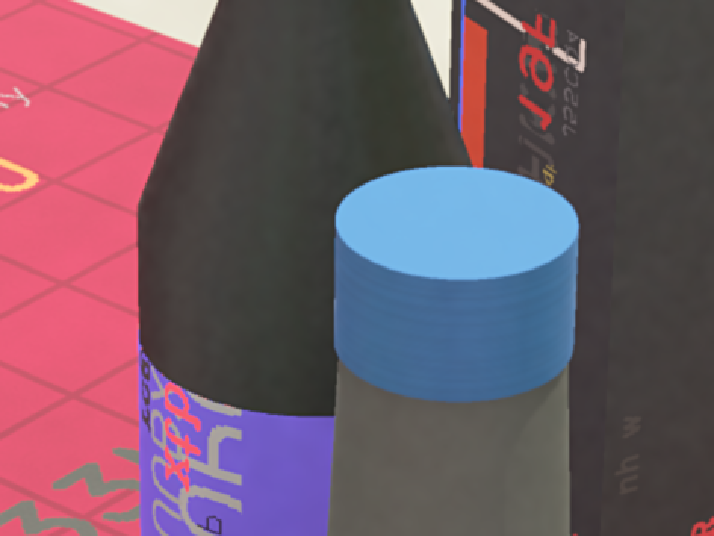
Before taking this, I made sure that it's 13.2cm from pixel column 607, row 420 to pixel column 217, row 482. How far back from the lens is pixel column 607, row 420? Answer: 73.8cm
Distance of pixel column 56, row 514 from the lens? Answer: 77.4cm
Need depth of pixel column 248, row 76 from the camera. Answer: 60.1cm
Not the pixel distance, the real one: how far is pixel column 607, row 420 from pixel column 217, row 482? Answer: 13.2cm
